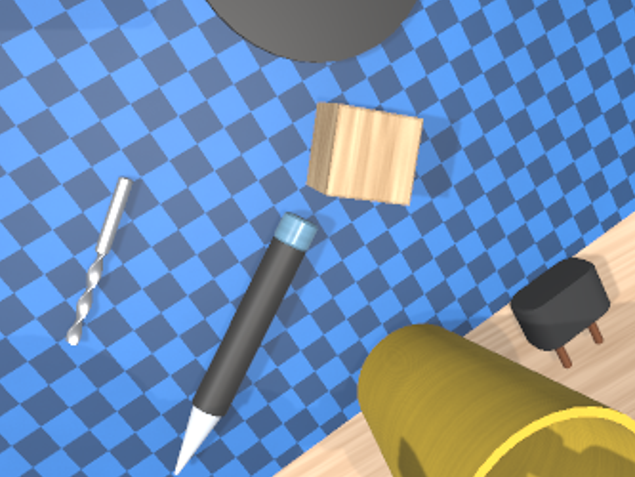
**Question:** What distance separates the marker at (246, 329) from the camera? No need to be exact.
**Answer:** Around 0.26 m.

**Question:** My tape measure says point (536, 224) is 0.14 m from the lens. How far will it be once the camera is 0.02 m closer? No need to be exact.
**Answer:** That comes to 0.12 m.

